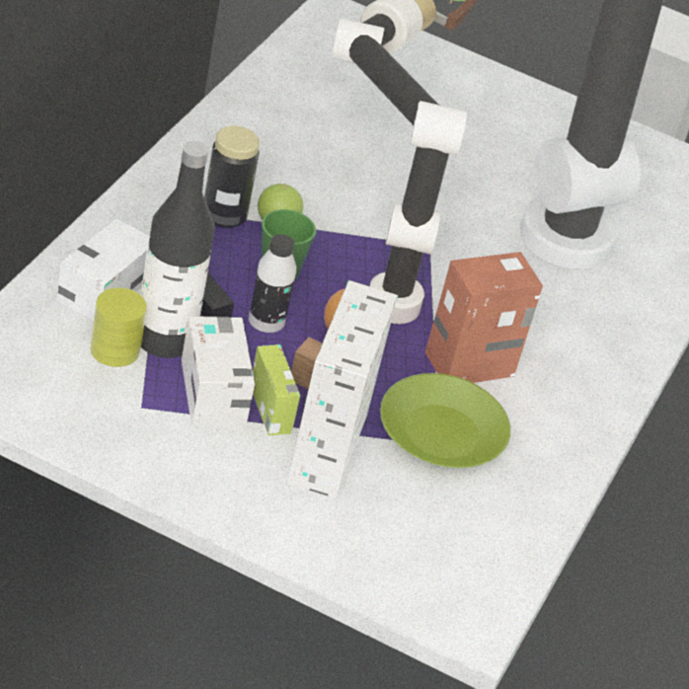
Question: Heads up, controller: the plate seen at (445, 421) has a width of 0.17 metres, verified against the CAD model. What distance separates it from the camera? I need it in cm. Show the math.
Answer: Real size = 17.0 cm (as stated)
Opposite edges: (382, 401), (508, 440)
Apparent size = sqrt((508 - 382)^2 + (440 - 401)^2) = 132 px
Focal length: about 2040 px
Depth = focal length * real size / apparent size = 2040 * 17.0 / 132 = 262.7 cm
